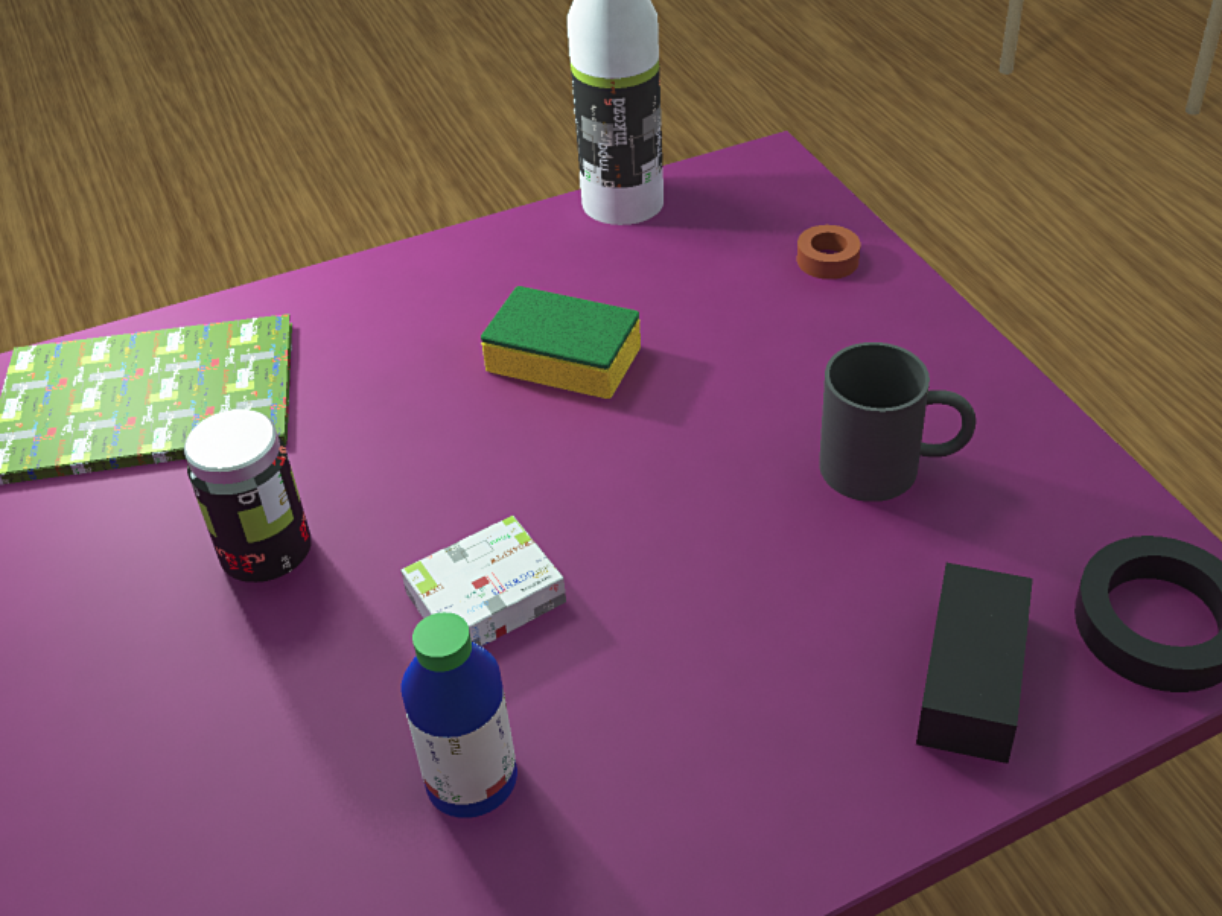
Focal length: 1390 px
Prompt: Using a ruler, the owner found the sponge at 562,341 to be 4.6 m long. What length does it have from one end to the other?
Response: 4.6 m can't be right. It looks like about 4.6 in.

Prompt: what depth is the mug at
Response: 38 in or so.

